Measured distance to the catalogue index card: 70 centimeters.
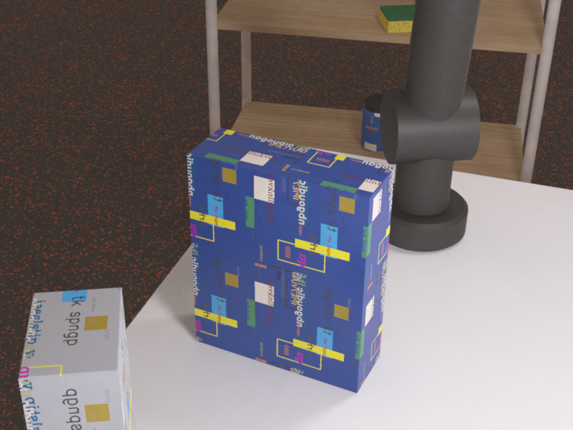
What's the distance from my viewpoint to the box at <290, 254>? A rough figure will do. ~77 centimeters.
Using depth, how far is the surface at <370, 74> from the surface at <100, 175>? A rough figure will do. ~101 centimeters.
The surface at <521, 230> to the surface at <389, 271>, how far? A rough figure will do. ~18 centimeters.
